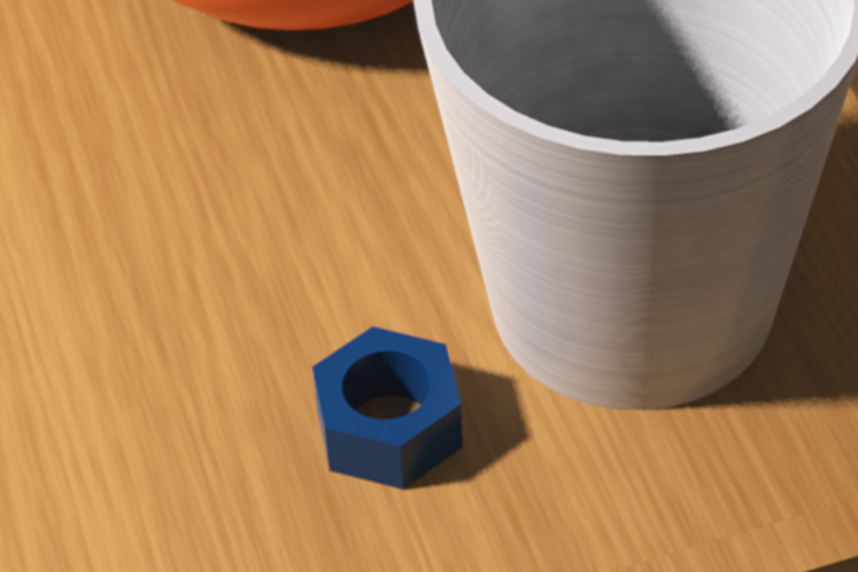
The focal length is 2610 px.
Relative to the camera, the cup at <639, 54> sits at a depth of 51 cm.
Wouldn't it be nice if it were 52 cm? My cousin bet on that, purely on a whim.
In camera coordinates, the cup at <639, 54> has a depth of 51 cm.
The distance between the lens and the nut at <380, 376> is 50 cm.
